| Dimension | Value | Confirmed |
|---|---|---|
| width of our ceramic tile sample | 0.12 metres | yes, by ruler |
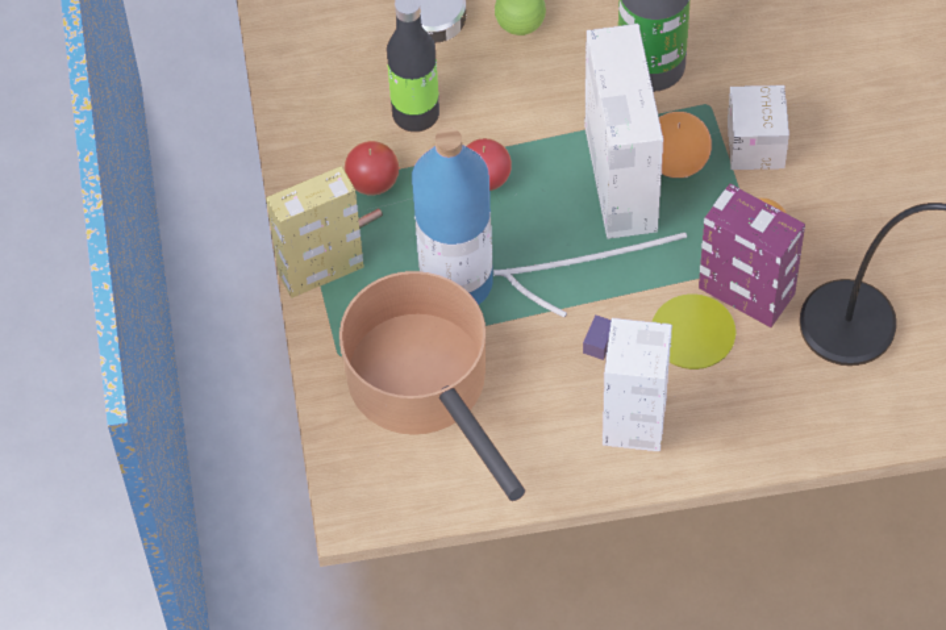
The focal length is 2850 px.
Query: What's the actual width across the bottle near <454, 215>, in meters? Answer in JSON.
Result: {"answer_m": 0.09}
